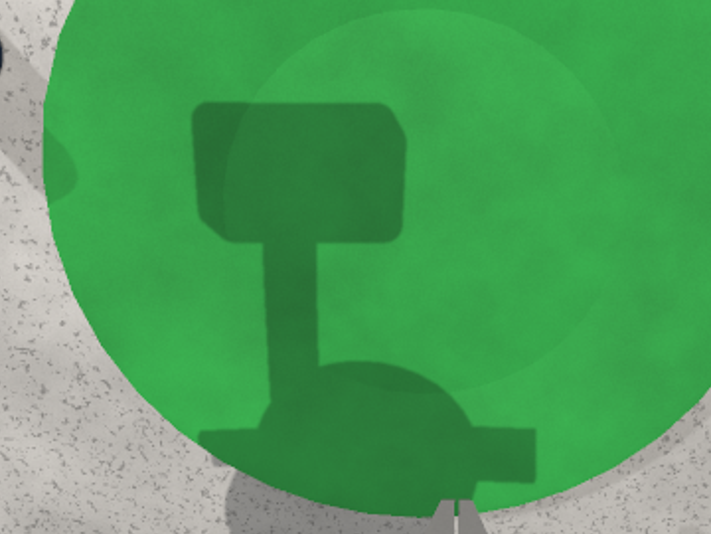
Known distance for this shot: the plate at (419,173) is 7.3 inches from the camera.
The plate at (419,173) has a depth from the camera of 7.3 inches.
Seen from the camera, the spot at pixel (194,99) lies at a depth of 7.1 inches.
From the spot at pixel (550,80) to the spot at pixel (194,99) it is 3.4 inches.
